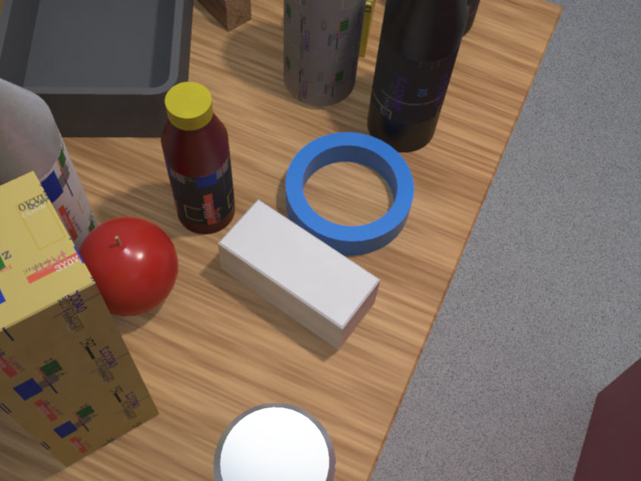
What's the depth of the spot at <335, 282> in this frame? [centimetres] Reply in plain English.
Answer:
55.5 cm from the camera.
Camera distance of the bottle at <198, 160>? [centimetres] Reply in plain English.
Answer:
I'd estimate 53.1 cm.
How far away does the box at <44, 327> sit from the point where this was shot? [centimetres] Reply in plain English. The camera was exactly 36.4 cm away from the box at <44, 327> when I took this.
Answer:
That's 36.4 cm.
